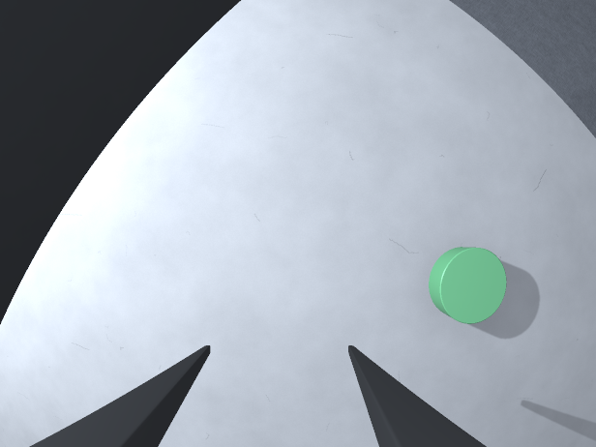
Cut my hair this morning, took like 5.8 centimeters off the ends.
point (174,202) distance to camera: 25.3 centimeters
